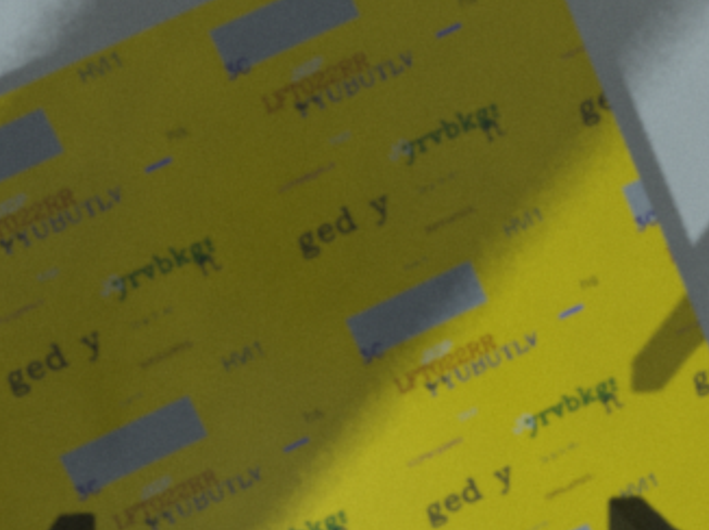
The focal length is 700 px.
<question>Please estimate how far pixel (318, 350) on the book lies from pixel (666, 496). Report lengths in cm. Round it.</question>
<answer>9 cm.</answer>
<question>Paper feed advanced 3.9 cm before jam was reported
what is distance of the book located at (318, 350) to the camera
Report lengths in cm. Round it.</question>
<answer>16 cm.</answer>
